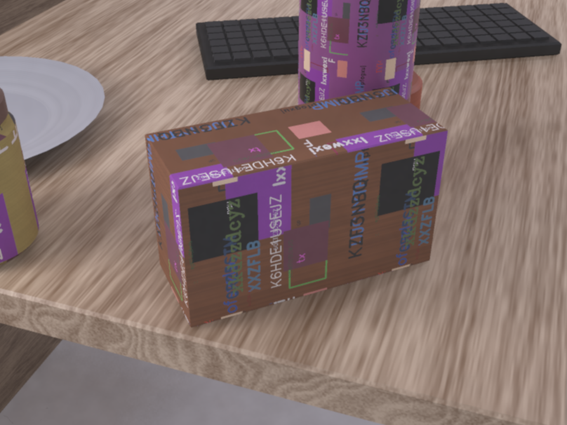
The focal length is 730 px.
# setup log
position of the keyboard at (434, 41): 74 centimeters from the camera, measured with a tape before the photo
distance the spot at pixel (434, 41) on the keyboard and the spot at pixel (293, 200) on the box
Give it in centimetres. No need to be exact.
41
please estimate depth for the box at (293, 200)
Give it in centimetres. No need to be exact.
39
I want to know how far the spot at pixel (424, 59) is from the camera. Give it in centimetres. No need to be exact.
73
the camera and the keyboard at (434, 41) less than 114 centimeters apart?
yes
